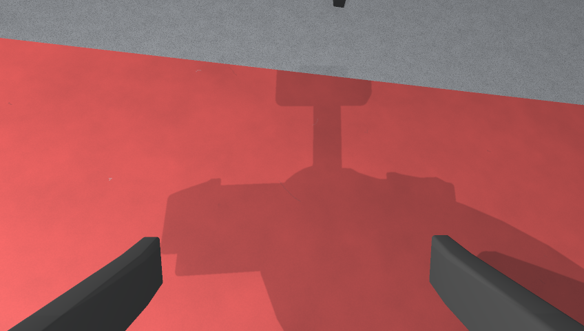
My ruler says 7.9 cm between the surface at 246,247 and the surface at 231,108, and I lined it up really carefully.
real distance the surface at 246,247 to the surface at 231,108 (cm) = 7.9
